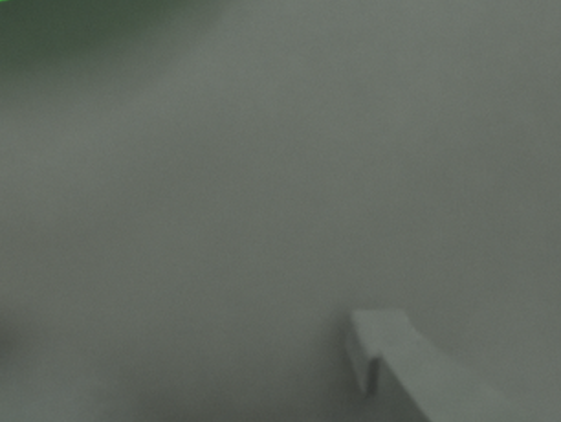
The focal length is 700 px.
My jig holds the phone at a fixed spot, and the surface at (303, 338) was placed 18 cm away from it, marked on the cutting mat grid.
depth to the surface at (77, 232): 18 cm.
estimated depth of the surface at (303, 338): 18 cm.
